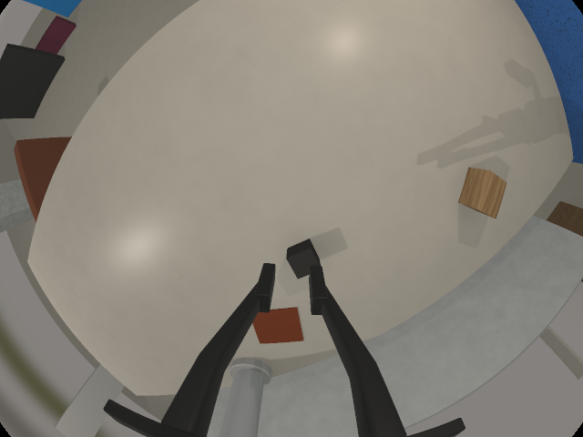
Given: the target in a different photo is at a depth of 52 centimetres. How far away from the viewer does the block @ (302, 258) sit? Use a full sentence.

Relative to the camera, the block @ (302, 258) sits at a depth of 27.2 centimetres.

